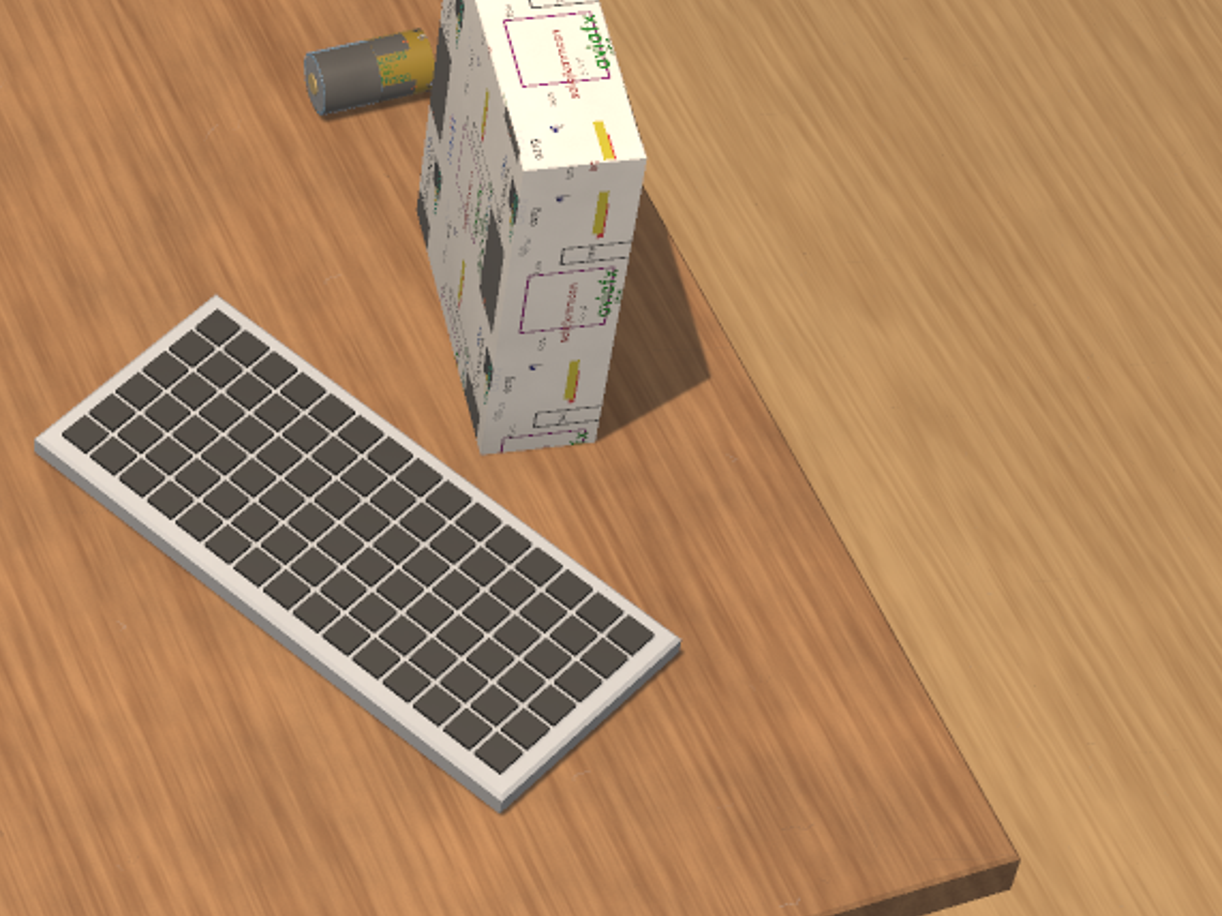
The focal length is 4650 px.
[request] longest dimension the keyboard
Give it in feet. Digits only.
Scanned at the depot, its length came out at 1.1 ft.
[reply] 1.1
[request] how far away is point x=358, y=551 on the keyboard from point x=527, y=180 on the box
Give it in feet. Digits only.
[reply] 0.8
